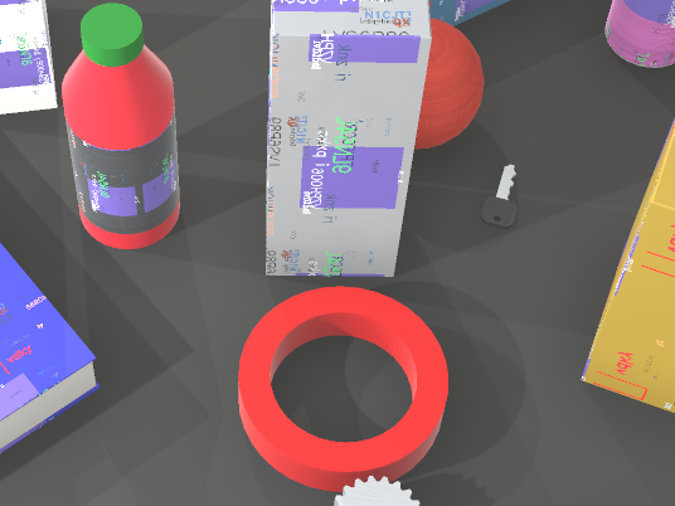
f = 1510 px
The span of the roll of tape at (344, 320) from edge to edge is 107 mm.
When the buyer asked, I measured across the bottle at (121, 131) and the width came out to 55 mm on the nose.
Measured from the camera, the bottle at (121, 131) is 765 mm away.
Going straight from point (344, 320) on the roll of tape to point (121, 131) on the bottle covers 158 mm.
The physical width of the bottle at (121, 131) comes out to 55 mm.
